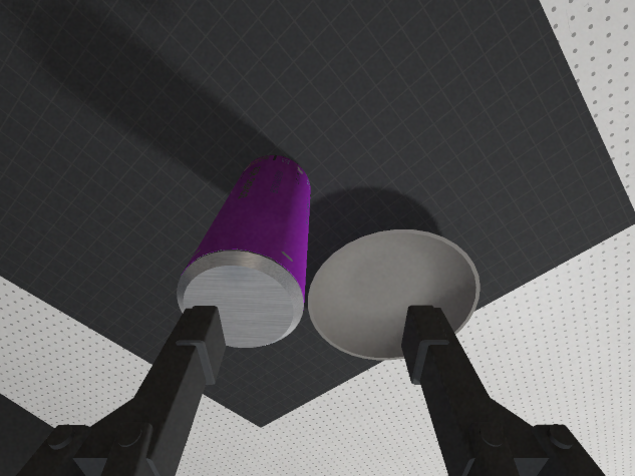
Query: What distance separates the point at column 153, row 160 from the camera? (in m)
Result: 0.24 metres, roughly.
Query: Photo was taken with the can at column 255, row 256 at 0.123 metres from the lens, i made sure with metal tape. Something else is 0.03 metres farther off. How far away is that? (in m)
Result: It works out to 0.153 metres.
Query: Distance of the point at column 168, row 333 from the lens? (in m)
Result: The camera is 0.324 metres from the point at column 168, row 333.
